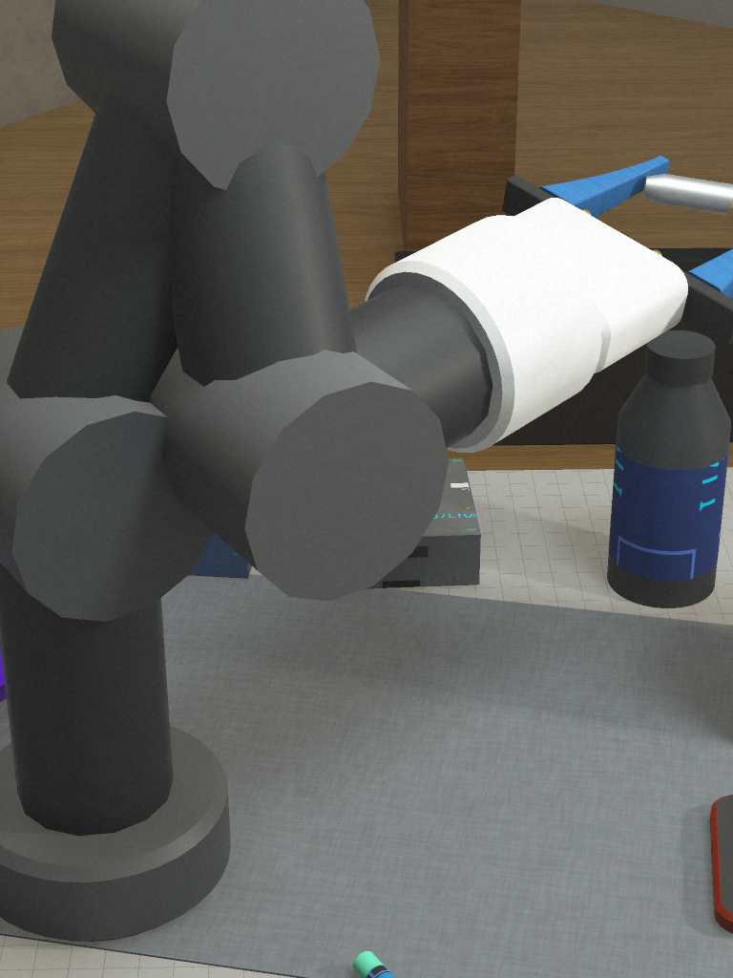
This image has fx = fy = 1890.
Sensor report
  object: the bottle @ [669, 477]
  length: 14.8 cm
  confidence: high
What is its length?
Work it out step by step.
True span = 14.8 cm, as given
No estimate is needed, so the answer is 14.8 cm.
